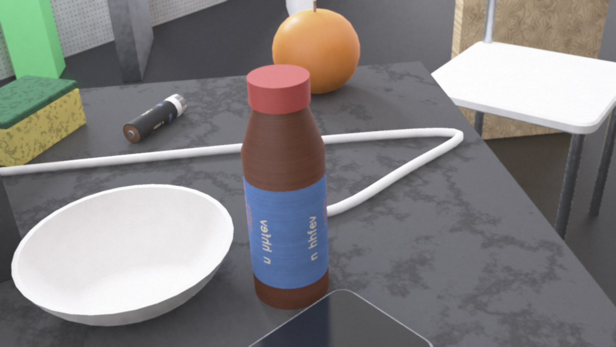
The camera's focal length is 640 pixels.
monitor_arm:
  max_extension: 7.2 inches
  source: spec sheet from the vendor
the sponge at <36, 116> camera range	19.9 inches
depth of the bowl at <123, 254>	15.4 inches
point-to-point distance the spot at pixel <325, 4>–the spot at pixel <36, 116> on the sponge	141.1 inches
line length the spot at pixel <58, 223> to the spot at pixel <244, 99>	10 inches
